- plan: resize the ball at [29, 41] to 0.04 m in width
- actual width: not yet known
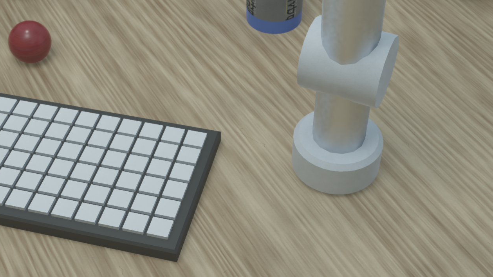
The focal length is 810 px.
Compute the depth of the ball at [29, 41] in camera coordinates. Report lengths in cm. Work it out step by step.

Actual span ≈ 3.9 cm
Edges: (14, 26), (45, 57)
Apparent span = √((45 - 14)² + (57 - 26)²) = 44 px
Depth = focal length × actual span / apparent span = 810 × 3.9 / 44 = 71.8 cm
